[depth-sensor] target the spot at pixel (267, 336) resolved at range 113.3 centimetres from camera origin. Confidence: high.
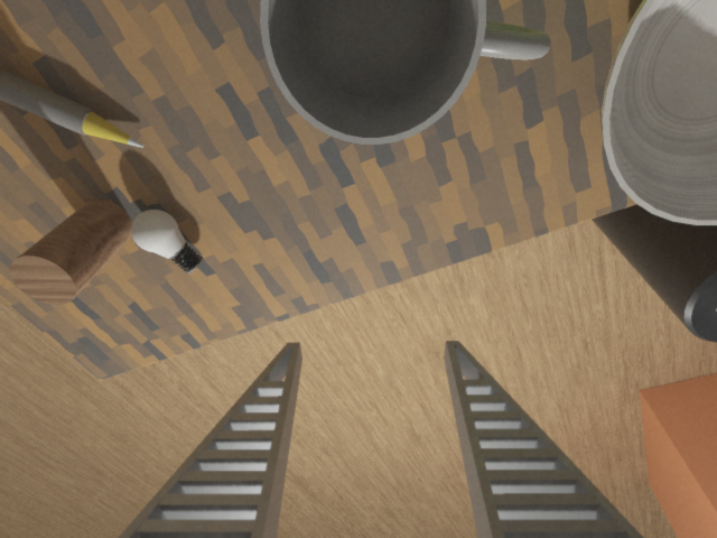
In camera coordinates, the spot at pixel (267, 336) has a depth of 113.3 centimetres.
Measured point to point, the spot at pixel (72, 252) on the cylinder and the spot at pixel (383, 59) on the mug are 19.6 centimetres apart.
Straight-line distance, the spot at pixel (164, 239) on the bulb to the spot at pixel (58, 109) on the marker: 8.5 centimetres.
